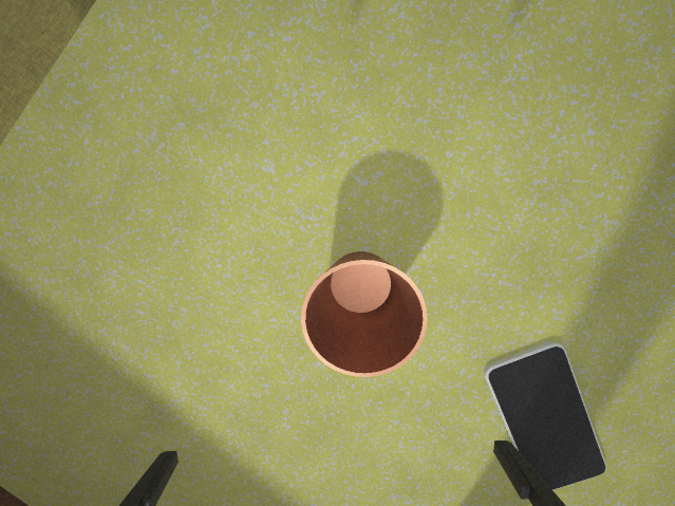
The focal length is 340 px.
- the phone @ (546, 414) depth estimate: 334 millimetres.
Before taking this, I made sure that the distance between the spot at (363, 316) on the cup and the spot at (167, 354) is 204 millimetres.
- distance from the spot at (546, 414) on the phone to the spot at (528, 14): 355 millimetres.
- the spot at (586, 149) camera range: 285 millimetres.
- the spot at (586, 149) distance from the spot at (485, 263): 124 millimetres.
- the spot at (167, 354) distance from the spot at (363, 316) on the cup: 204 millimetres.
